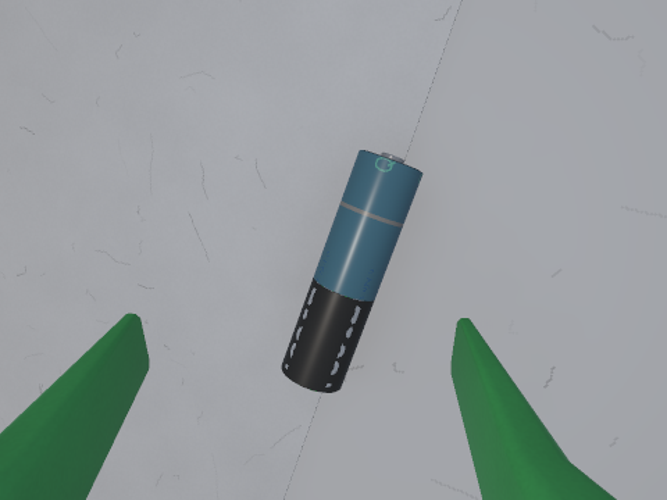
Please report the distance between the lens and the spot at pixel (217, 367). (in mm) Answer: Depth: 162 millimeters.
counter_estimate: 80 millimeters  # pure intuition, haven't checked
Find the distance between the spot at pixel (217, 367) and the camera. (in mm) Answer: 162 millimeters.
